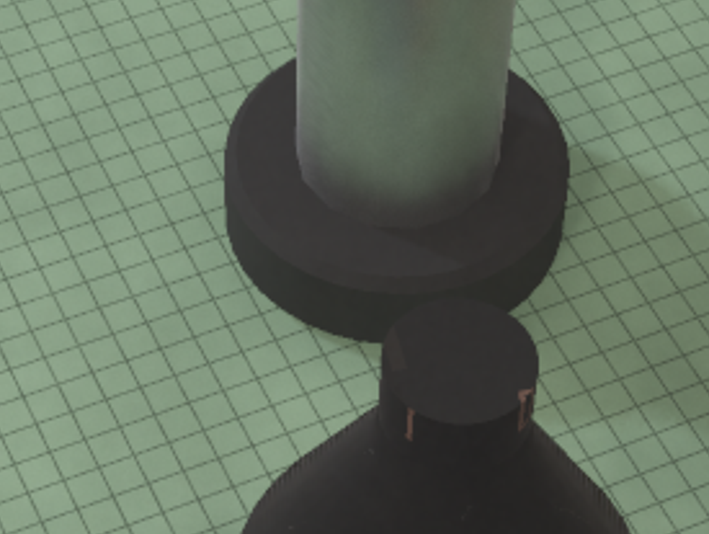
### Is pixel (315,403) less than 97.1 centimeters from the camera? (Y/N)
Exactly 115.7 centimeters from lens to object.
N

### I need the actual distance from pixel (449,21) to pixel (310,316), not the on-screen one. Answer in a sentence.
From pixel (449,21) to pixel (310,316) it is 16.6 centimeters.

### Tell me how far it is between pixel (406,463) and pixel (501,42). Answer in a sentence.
As the crow flies, pixel (406,463) to pixel (501,42) is 45.5 centimeters.

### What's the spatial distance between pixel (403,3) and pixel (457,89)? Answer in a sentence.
The segment joining pixel (403,3) and pixel (457,89) has a length of 5.8 centimeters.

